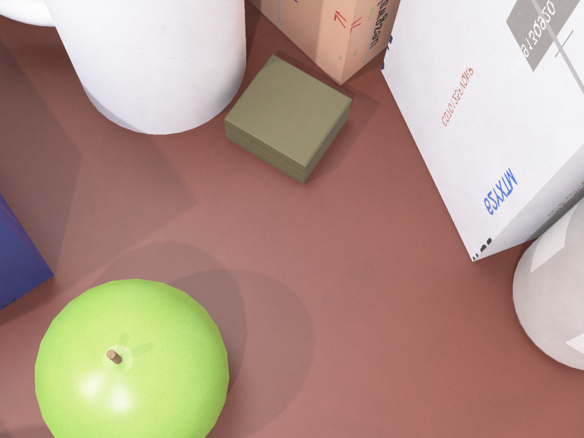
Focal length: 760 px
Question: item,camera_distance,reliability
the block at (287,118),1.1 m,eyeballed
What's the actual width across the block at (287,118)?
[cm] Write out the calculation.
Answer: Distance from the camera ~ 28.1 cm
Endpoints: (244, 91), (330, 143)
Span in pixels = sqrt((330 - 244)**2 + (143 - 91)**2) = 100 px
Actual span = distance from the camera * span in pixels / focal length = 28.1 * 100 / 760 = 3.7 cm
